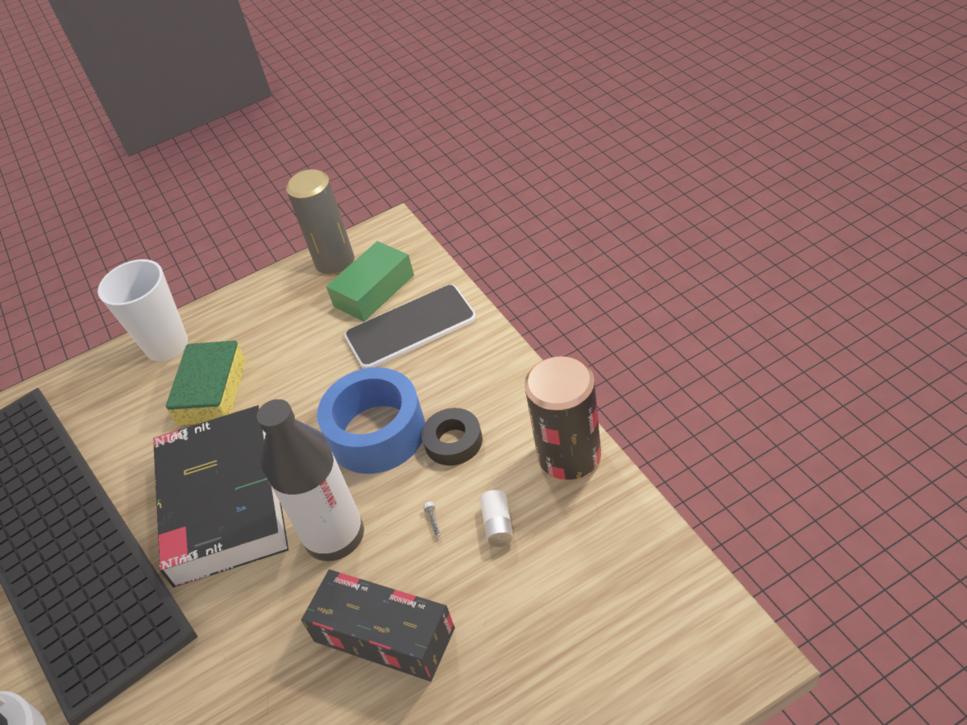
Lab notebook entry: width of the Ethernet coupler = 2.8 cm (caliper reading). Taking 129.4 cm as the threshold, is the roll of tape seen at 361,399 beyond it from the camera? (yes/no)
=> No
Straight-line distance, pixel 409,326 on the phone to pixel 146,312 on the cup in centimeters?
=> 30.5 cm
